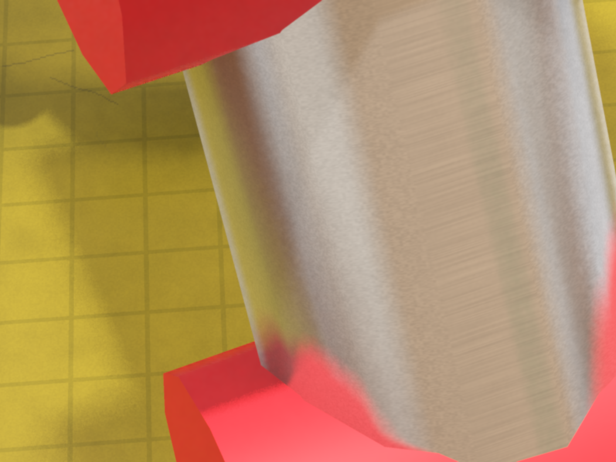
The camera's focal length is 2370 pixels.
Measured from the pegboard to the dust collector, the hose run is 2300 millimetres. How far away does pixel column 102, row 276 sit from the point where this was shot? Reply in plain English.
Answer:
That's 790 millimetres.
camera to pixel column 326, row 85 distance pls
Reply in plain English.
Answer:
Roughly 446 millimetres.
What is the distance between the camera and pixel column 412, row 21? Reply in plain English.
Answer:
That's 441 millimetres.
